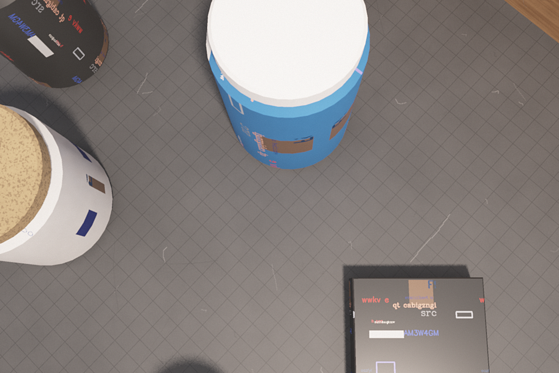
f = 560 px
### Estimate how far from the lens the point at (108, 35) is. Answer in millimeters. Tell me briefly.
The point at (108, 35) sits 434 millimeters from the camera.

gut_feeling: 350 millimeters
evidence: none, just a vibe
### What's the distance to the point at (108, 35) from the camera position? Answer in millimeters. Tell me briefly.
The point at (108, 35) has a depth from the camera of 434 millimeters.

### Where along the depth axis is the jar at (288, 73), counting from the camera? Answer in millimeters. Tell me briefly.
The z-distance from the camera to the jar at (288, 73) is 270 millimeters.

